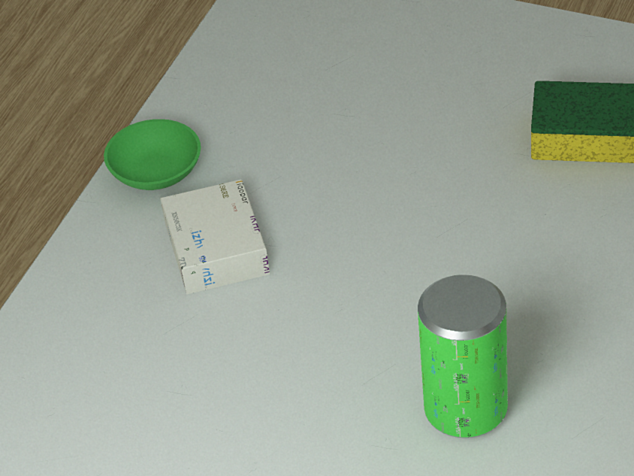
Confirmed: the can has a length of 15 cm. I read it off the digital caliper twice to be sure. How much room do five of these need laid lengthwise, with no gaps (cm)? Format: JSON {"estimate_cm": 75}
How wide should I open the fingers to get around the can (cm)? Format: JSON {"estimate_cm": 7}
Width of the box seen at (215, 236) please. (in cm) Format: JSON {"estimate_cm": 8}
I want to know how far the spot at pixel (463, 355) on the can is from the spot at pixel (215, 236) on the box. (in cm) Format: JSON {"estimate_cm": 34}
